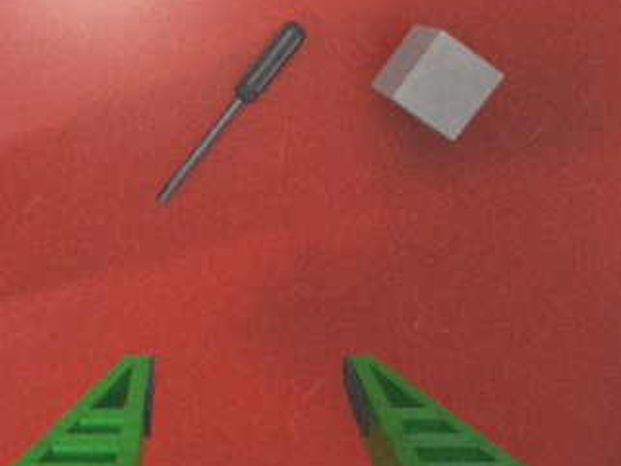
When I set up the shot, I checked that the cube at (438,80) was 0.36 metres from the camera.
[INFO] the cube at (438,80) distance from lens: 0.36 metres
